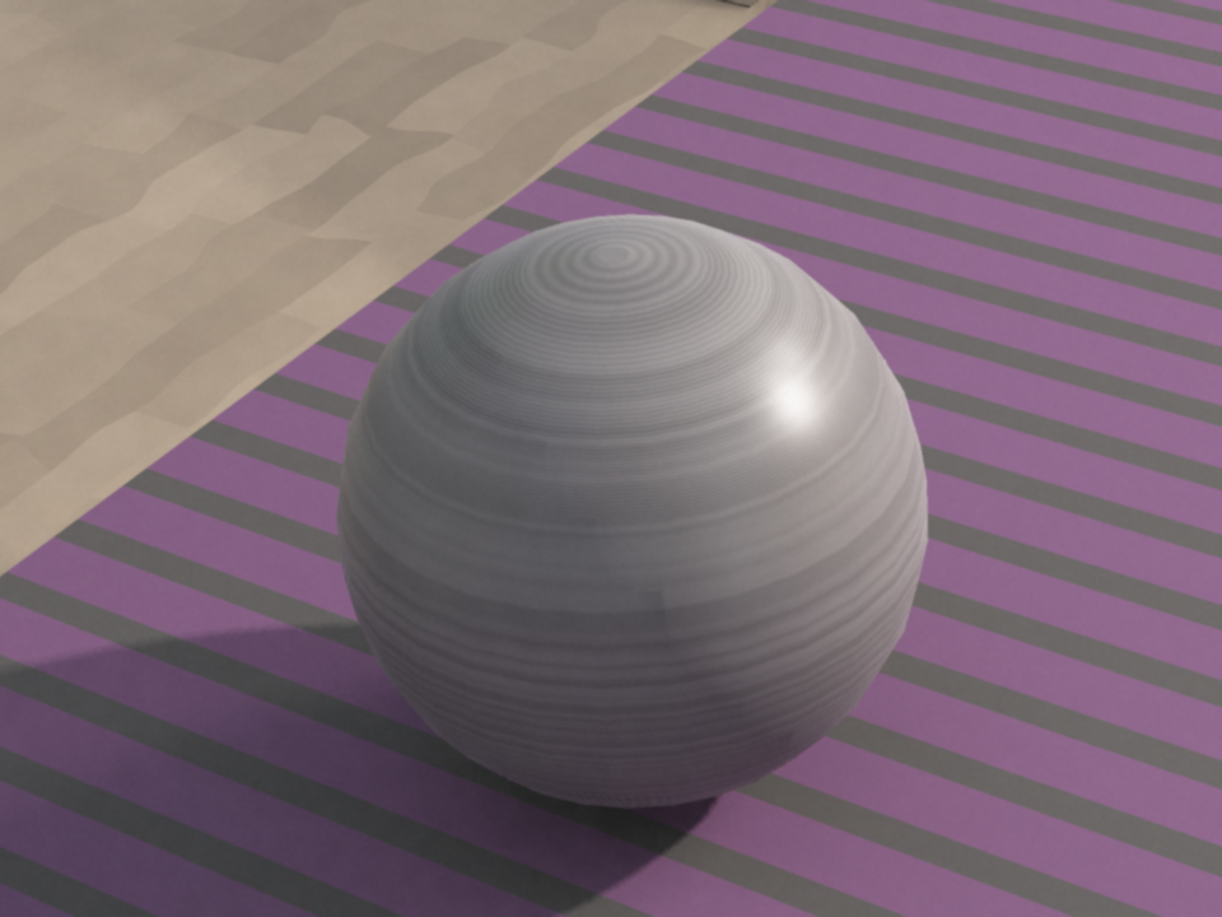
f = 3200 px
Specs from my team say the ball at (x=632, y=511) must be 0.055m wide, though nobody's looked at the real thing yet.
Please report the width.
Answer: Roughly 0.065m
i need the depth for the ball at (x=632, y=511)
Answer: Roughly 0.33m
